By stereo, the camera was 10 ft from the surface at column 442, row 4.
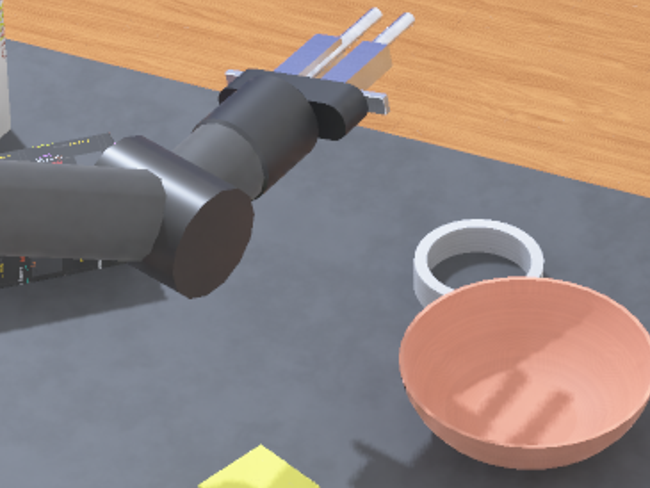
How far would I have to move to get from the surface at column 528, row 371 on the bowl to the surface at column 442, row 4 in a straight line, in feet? 3.7 ft.
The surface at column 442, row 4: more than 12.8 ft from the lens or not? No.
